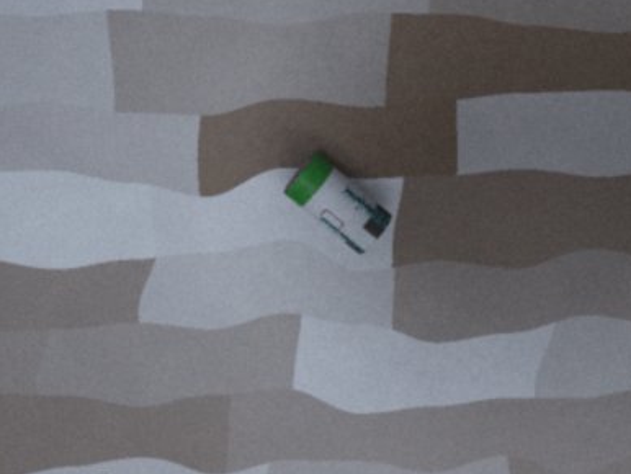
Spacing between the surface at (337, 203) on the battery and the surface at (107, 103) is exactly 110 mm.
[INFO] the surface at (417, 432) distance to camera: 407 mm.
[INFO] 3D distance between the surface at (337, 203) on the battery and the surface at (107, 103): 110 mm.
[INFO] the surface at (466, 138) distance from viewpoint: 373 mm.
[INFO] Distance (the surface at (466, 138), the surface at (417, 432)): 143 mm.
